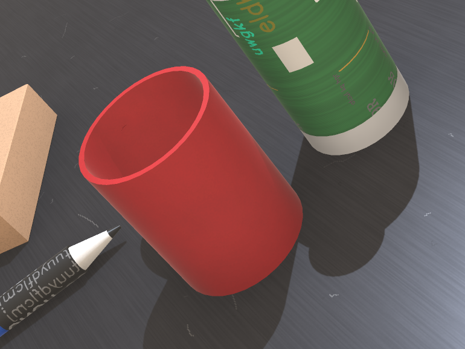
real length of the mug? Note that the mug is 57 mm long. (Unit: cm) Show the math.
Actual span = 5.7 cm (your figure)
No estimate is needed, so the answer is 5.7 cm.
